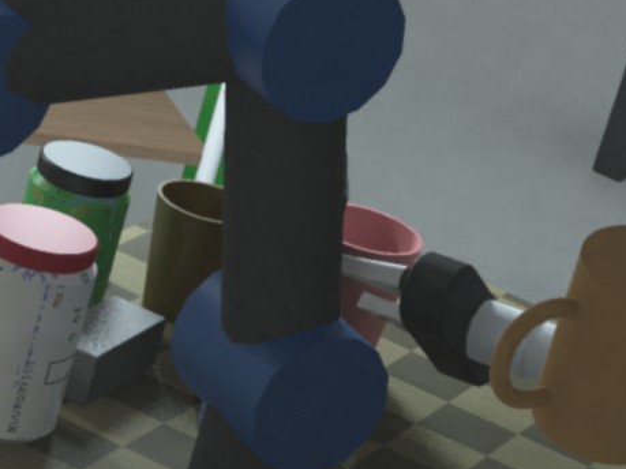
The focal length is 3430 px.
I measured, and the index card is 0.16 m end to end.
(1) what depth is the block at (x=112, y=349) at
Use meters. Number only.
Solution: 2.37
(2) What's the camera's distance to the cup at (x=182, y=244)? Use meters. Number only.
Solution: 2.51
